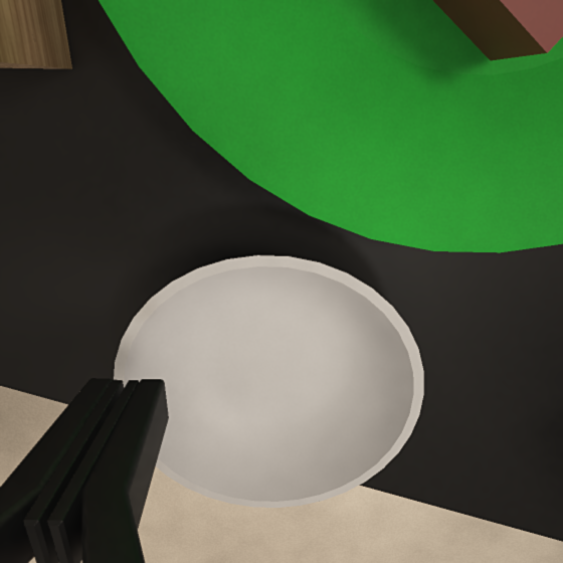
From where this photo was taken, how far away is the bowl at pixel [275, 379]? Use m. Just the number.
0.153
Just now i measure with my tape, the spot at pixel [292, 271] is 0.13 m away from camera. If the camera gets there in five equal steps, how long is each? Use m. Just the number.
0.026
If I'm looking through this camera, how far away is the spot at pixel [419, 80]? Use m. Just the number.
0.119
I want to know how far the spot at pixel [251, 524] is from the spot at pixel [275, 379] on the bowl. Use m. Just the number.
0.088
